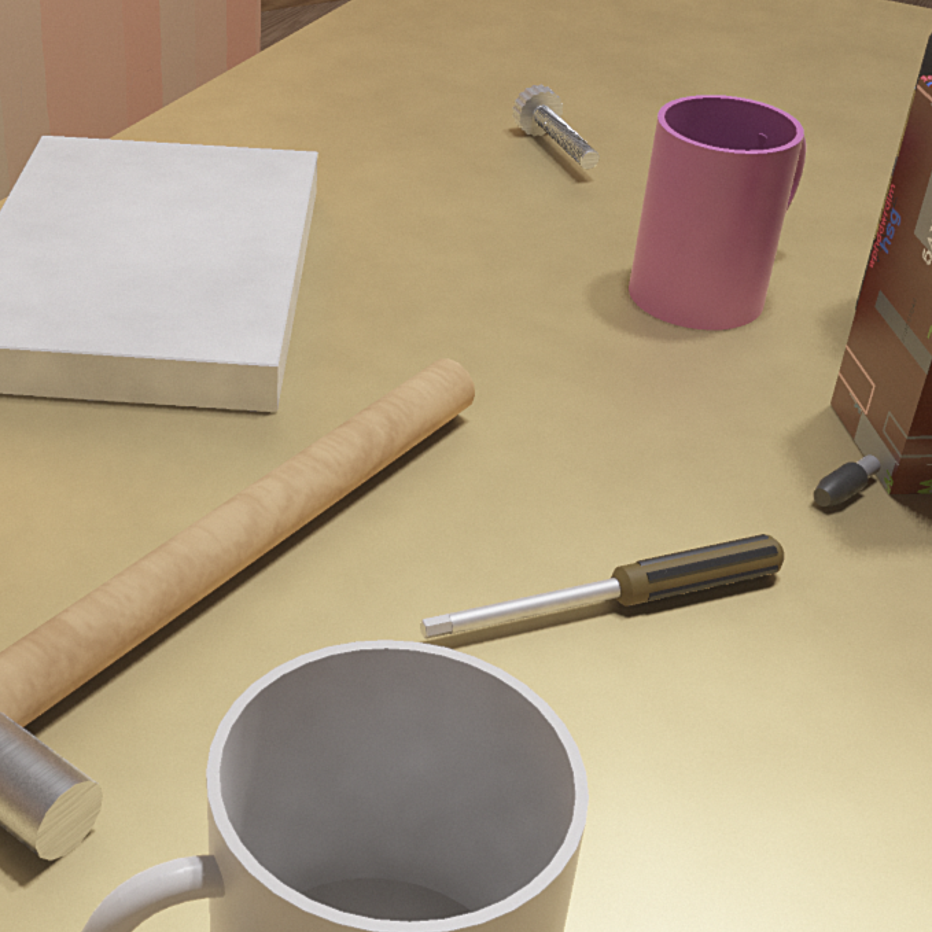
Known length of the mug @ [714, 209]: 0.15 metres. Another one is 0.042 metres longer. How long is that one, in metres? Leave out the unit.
0.192
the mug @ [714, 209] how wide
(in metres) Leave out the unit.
0.084
